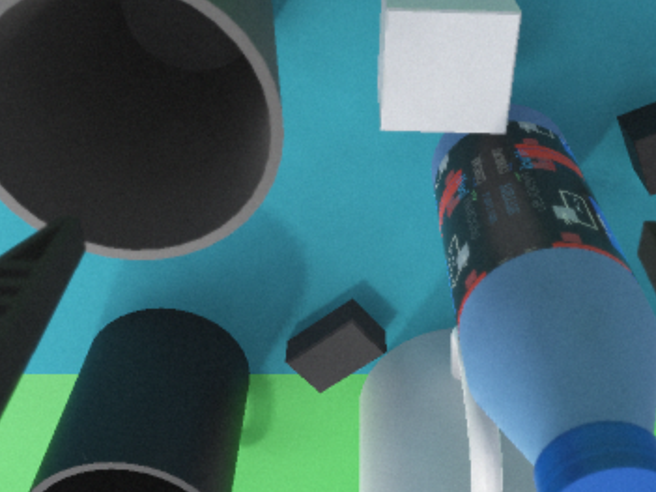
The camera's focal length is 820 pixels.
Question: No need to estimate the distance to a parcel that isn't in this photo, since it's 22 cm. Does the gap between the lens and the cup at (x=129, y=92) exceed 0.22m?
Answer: yes

